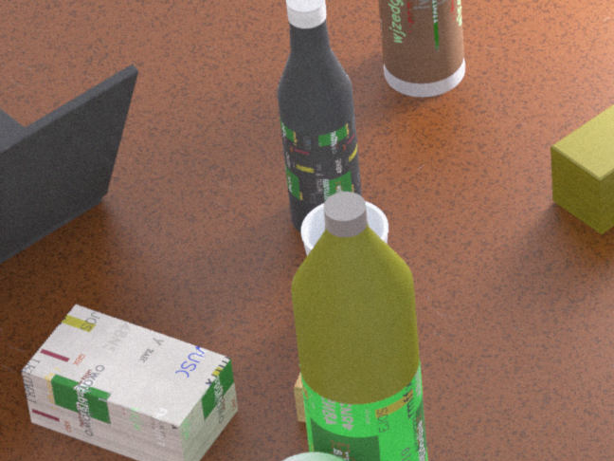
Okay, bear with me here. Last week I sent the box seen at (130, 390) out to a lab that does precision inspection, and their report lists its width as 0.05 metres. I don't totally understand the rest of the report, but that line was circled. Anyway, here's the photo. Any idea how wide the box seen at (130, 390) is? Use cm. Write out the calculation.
True size: about 5.0 cm (as stated)
So the width is 5.0 cm.
